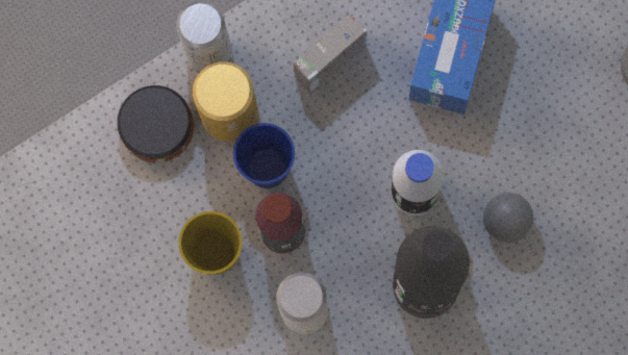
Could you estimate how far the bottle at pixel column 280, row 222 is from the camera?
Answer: 1.96 metres
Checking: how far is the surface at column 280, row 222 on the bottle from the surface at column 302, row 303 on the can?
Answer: 0.09 metres
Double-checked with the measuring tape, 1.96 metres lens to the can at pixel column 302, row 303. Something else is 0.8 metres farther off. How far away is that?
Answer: 2.76 metres
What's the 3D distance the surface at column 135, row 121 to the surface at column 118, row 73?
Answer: 0.98 metres
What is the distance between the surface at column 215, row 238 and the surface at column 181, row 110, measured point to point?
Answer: 0.15 metres
